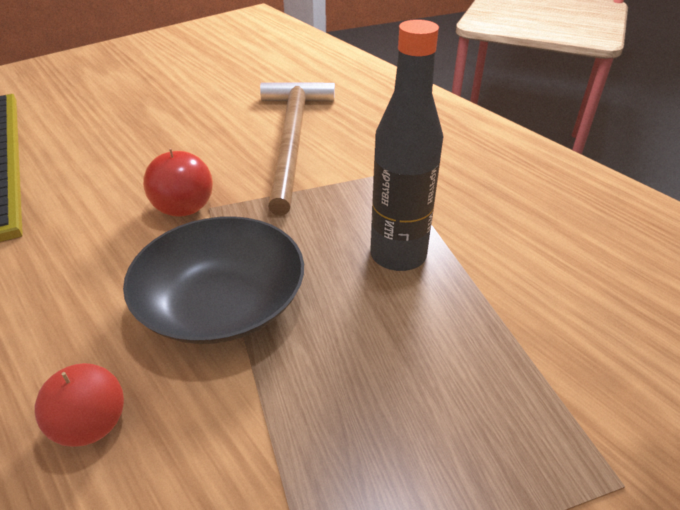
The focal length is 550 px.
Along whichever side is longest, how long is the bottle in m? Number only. 0.233
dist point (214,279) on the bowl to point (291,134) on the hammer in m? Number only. 0.255
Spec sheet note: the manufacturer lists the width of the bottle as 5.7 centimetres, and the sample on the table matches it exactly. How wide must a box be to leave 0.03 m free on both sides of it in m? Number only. 0.117
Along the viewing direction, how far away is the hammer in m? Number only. 0.709
